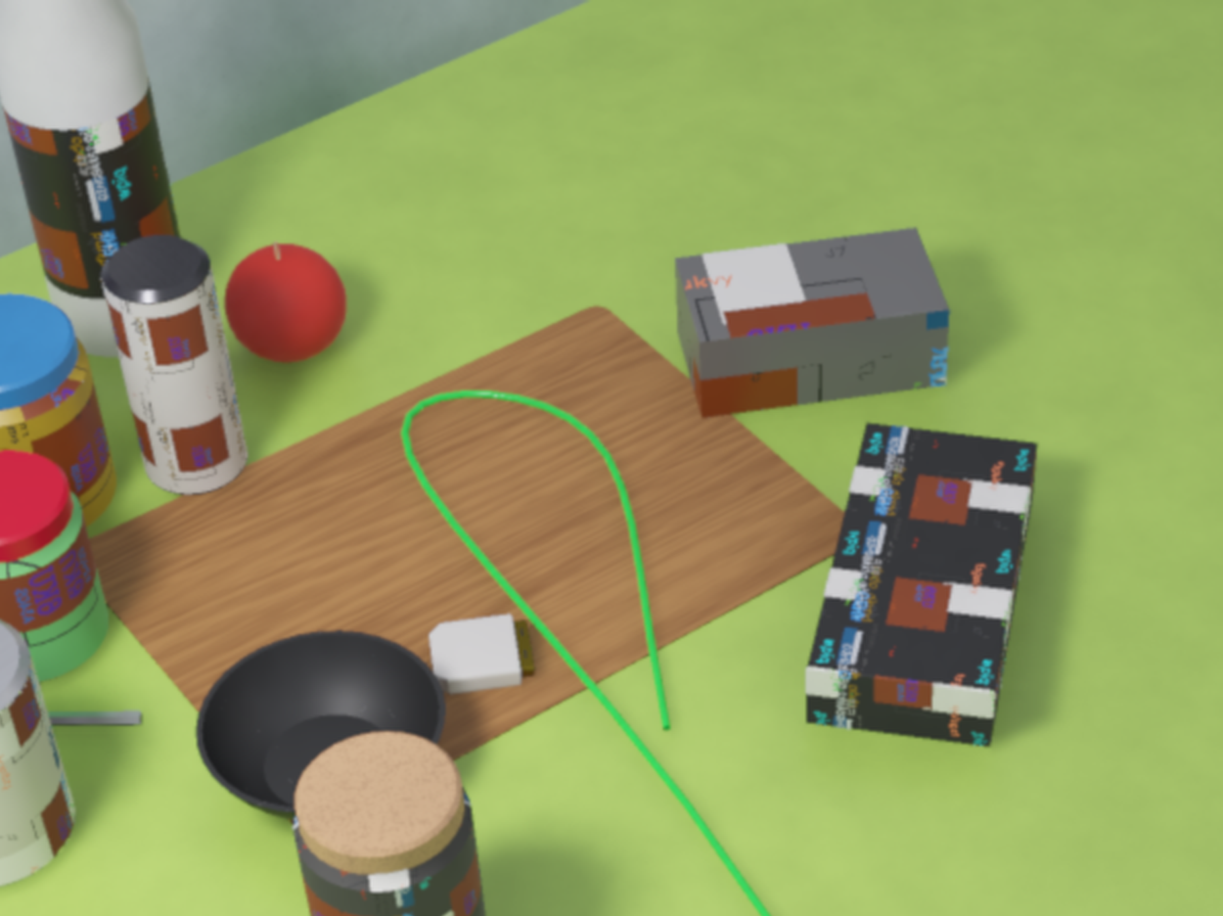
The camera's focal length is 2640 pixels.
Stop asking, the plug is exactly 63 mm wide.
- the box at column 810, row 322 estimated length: 195 mm
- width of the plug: 63 mm
